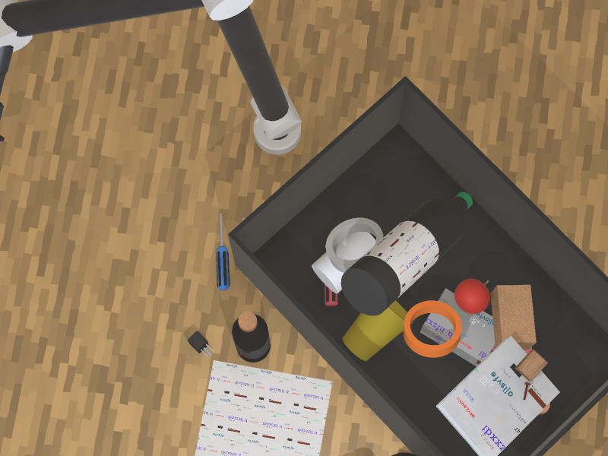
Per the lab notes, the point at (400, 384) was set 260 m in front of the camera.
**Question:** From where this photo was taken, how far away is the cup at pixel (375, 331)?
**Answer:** 249 cm.

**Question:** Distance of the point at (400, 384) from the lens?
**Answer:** It looks closer to 256 cm, so I'd double-check that 260 m.

